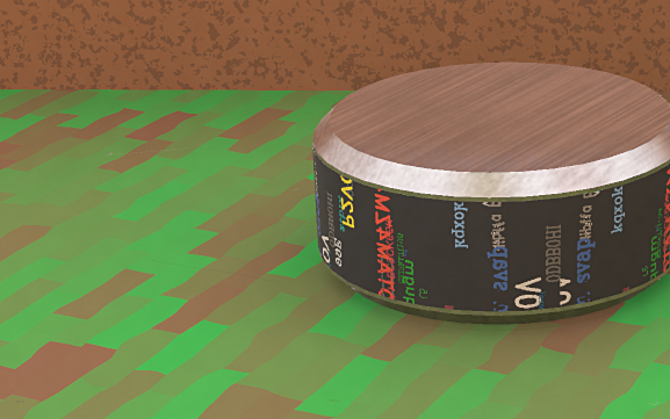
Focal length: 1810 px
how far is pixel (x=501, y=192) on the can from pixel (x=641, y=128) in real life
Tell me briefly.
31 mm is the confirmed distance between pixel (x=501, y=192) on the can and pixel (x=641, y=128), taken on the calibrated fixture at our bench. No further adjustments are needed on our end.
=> Straight line: 31 mm.
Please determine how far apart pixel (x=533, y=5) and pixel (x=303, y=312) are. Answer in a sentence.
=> It comes to 120 mm.
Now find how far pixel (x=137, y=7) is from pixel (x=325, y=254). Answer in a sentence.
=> It comes to 120 mm.
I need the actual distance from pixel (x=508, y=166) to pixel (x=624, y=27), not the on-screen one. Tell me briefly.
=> Straight line: 116 mm.
